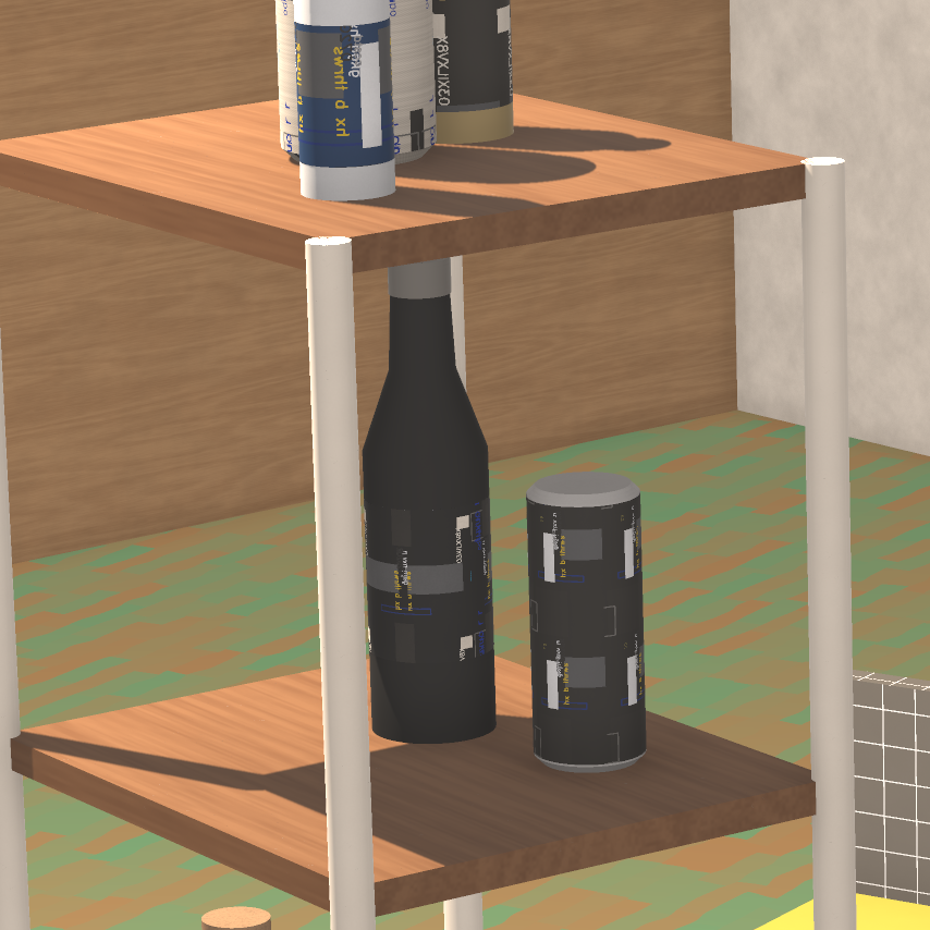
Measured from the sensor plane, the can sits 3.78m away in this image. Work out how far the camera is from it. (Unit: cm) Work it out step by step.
Distance from the camera = 378.0 cm (your figure)
Answer: 378.0 cm
